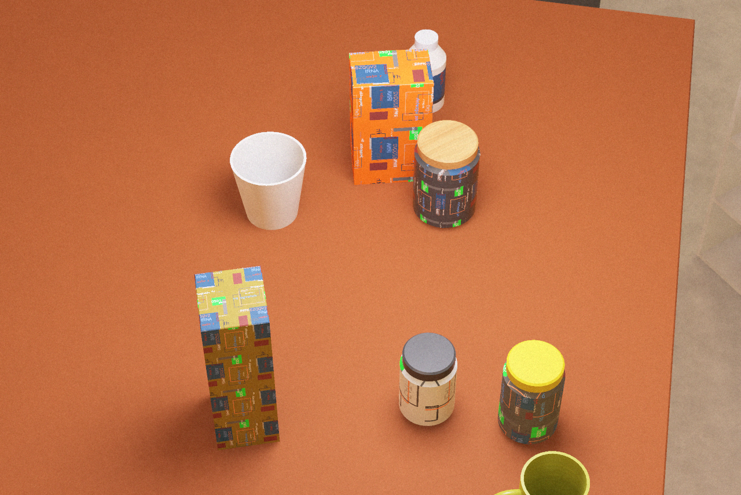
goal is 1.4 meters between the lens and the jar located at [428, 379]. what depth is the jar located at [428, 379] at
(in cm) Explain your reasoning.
Physical span: about 5.9 cm
Endpoints: (399, 378), (456, 380)
Span in the image = sqrt((456 - 399)^2 + (380 - 378)^2) = 57 px
Focal length: about 1410 px
Depth = focal length * physical span / span in the image = 1410 * 5.9 / 57 = 145.9 cm
